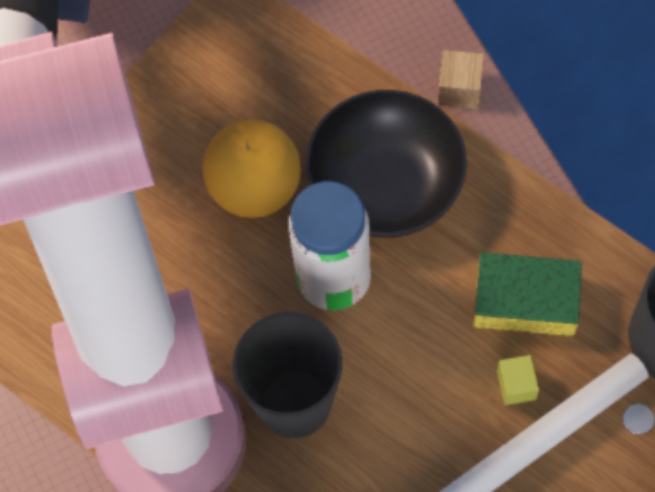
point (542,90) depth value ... 2.35 m
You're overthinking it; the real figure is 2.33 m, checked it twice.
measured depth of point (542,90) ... 2.33 m
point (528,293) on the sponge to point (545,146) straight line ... 0.16 m
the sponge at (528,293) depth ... 1.33 m
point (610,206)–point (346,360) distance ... 1 m
